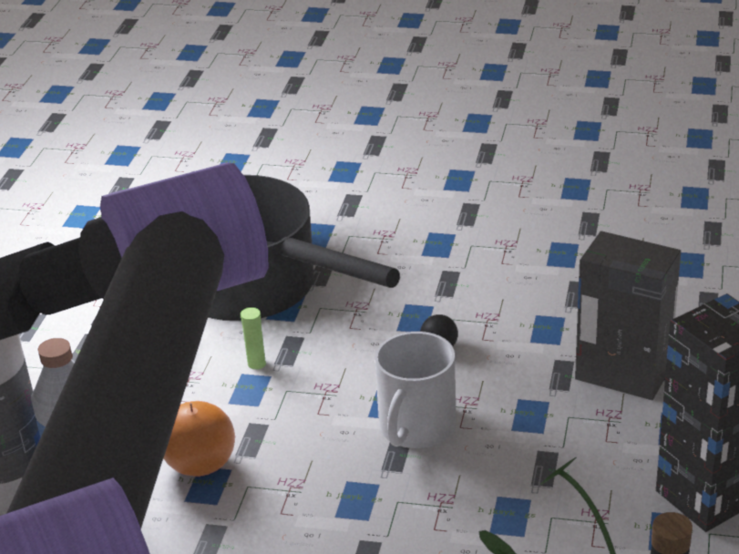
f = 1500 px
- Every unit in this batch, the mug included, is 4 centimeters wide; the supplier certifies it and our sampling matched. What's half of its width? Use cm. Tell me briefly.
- That would be 2 centimeters.
